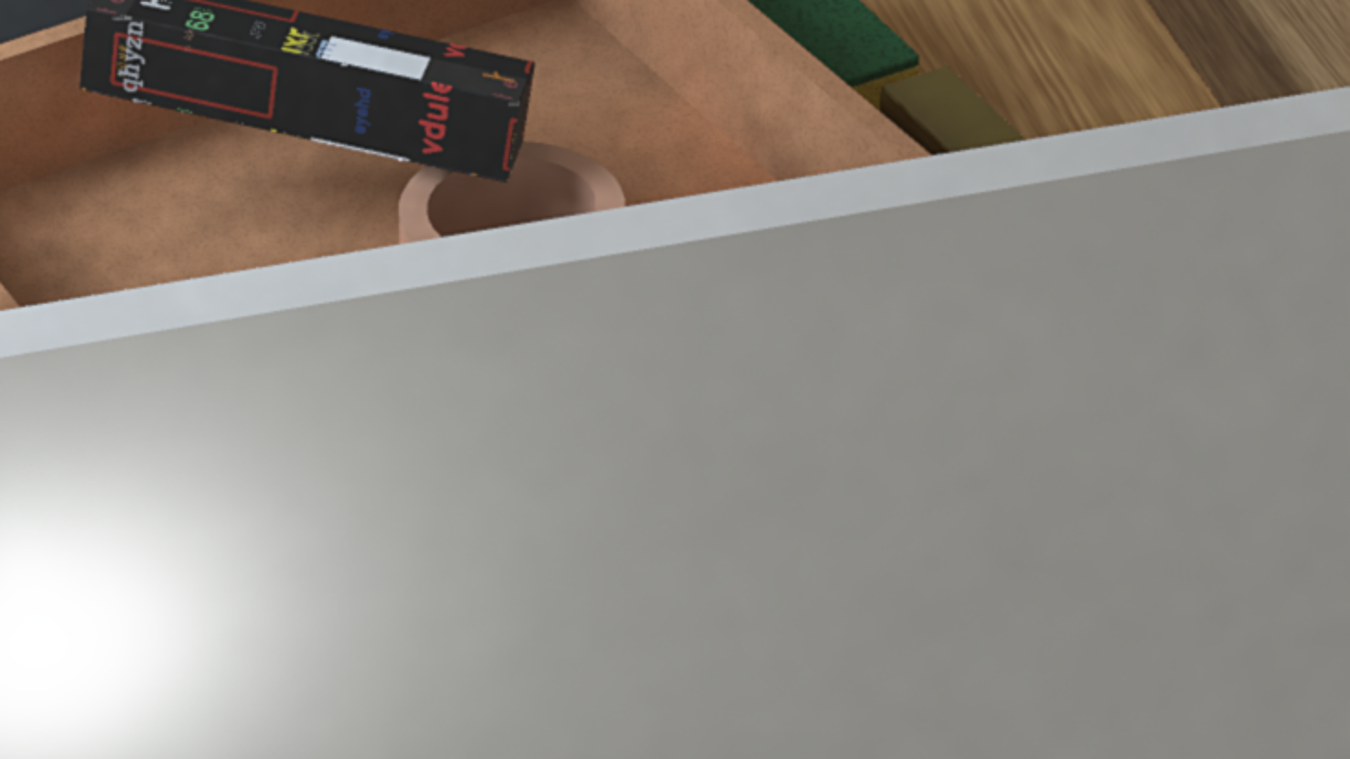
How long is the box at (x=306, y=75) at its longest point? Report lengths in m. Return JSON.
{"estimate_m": 0.2}

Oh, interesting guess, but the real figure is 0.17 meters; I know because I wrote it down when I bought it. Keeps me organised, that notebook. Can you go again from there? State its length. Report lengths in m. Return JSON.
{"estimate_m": 0.17}

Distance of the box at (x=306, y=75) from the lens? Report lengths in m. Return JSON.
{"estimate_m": 1.46}

